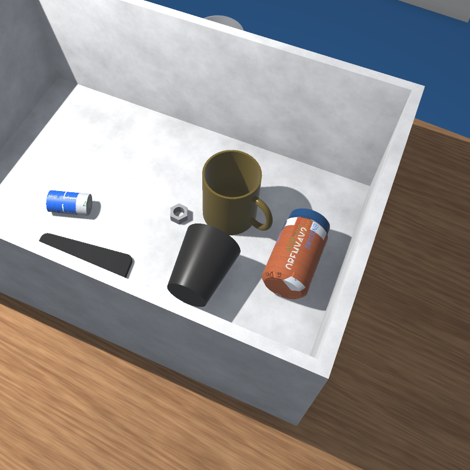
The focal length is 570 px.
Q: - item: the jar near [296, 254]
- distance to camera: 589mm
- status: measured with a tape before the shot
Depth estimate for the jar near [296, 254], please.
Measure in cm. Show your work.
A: Depth ≈ 58.9 cm (given)
No estimate is needed, so the answer is 58.9 cm.
